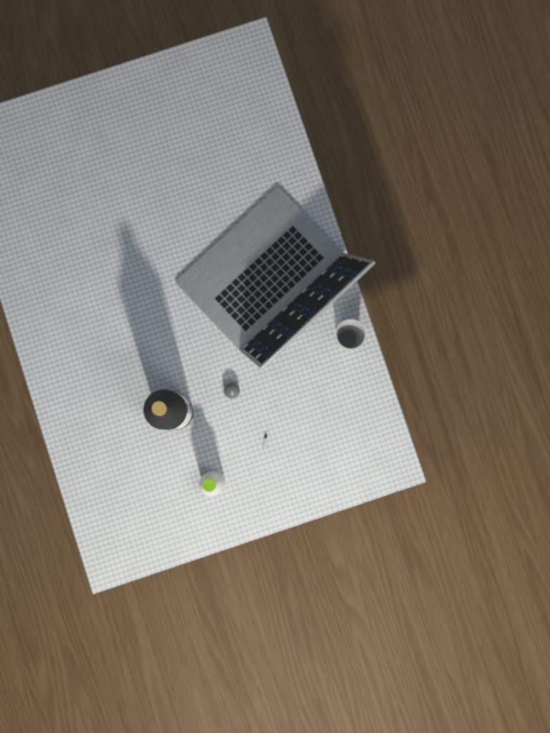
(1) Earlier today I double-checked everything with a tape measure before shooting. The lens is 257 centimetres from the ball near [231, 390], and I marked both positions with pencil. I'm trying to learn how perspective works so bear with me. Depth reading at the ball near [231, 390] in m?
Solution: 2.57 m
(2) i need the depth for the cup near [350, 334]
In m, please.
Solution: 2.62 m
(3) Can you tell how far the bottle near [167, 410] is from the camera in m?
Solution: 2.28 m
